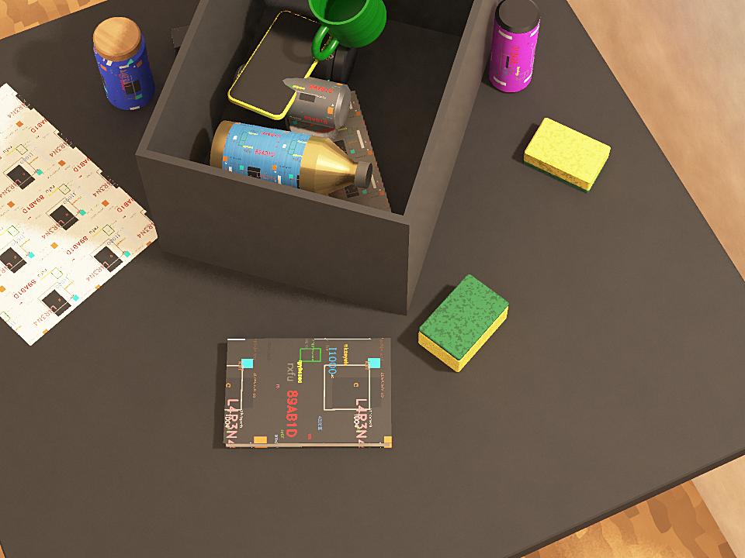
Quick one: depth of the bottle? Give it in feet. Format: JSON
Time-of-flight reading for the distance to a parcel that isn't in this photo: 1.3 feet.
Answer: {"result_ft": 5.8}
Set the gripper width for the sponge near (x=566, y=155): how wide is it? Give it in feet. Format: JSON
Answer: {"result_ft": 0.2}
